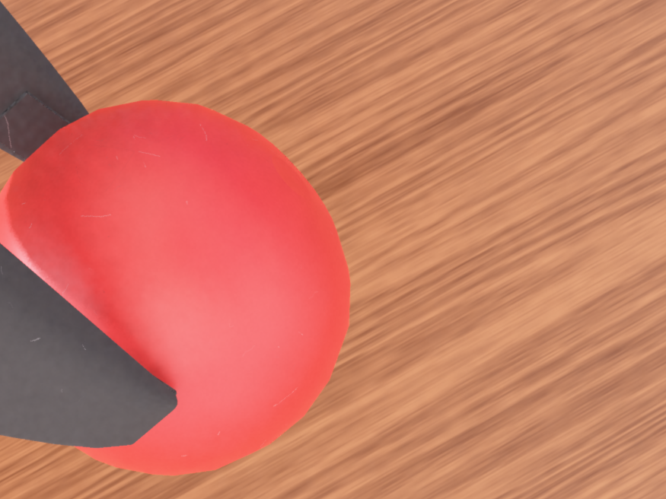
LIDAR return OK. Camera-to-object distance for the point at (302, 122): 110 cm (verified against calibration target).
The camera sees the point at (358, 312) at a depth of 106.5 cm.
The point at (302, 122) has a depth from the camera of 110 cm.
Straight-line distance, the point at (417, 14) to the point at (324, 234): 80.1 cm.
